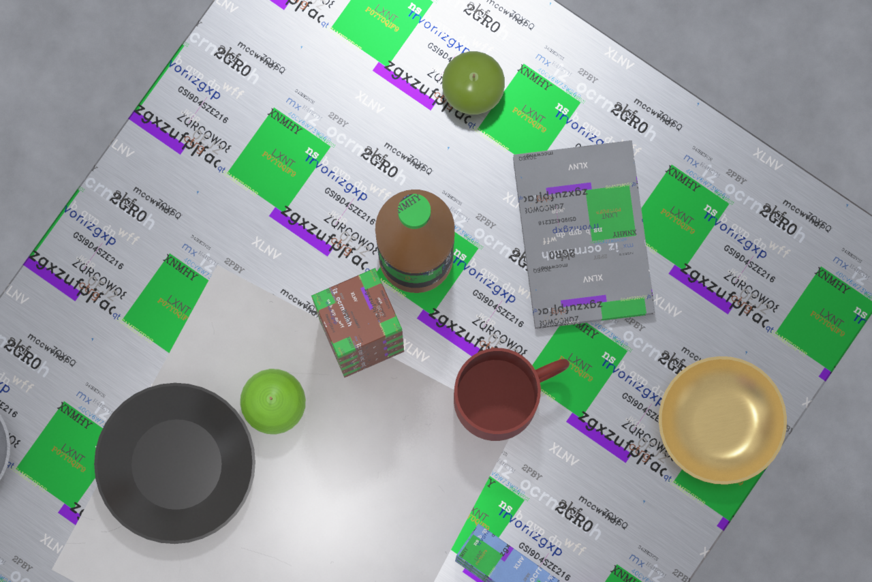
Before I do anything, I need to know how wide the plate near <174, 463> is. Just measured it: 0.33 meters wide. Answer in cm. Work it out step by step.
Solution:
True size ~ 33.0 cm (as stated)
So the width is 33.0 cm.
